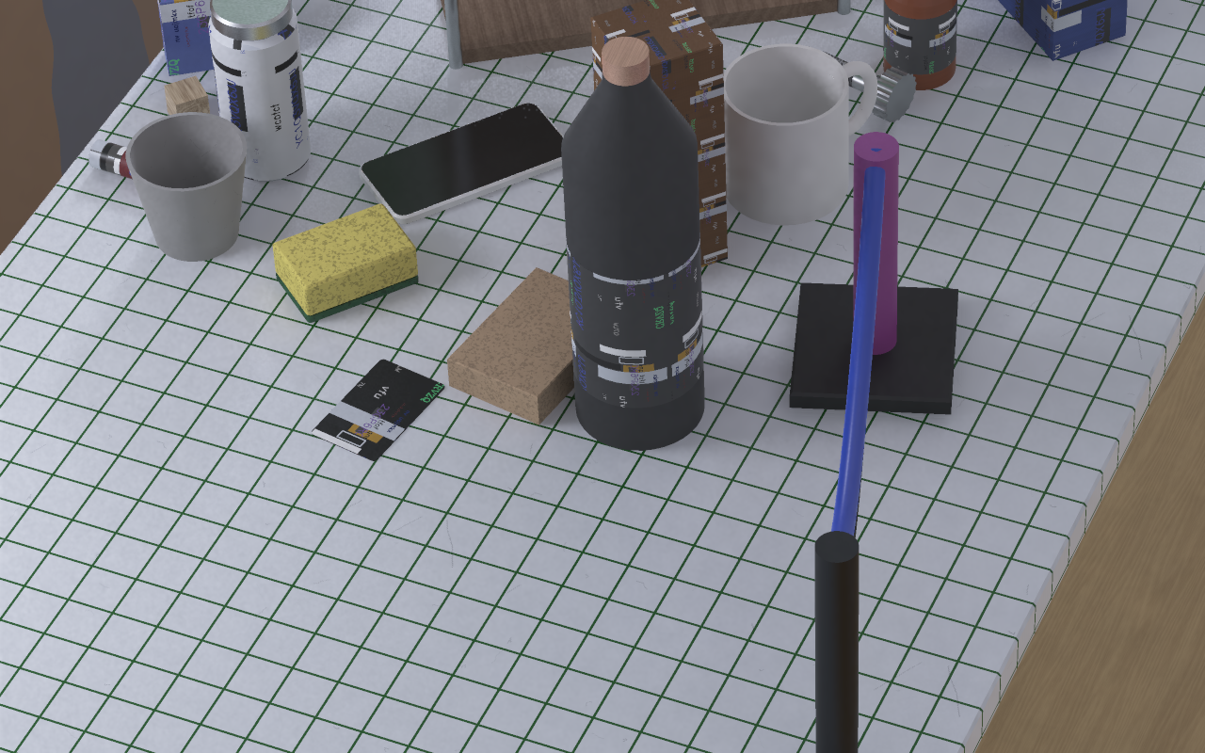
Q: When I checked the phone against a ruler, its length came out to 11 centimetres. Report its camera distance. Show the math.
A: Physical size ≈ 11.0 cm (your figure)
Opposite edges: (375, 197), (557, 129)
Apparent size = √((557 − 375)² + (197 − 129)²) = 194 px
Focal length ≈ 4560 px
Distance from the camera = focal length × physical size / apparent size = 4560 × 11.0 / 194 = 258.6 cm
